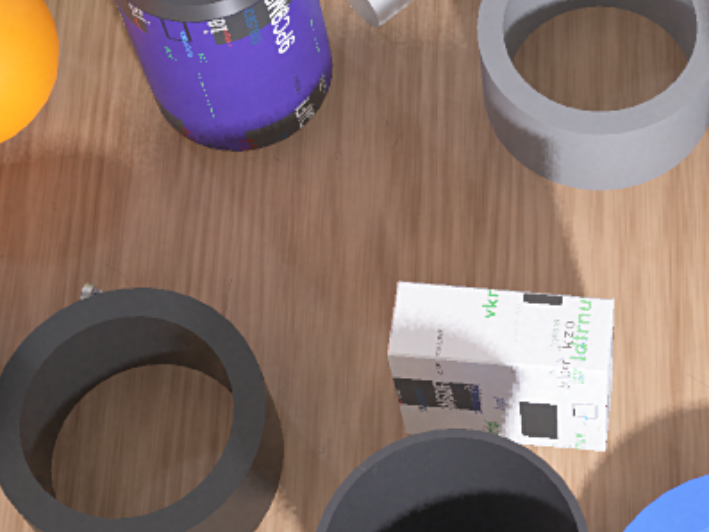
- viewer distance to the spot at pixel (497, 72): 78.6 cm
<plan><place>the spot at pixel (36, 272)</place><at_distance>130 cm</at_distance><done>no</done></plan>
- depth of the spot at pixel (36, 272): 82.5 cm
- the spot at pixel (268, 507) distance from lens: 77.4 cm
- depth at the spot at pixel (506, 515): 70.5 cm
